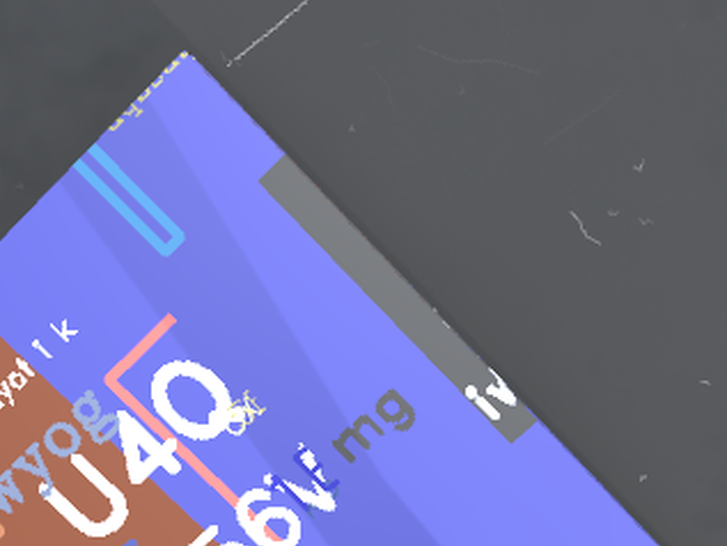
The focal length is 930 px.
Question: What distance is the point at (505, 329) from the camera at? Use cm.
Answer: ~16.8 centimetres

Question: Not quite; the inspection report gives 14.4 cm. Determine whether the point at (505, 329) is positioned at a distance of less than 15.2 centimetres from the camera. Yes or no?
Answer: yes

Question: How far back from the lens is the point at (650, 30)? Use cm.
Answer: ~13.9 centimetres

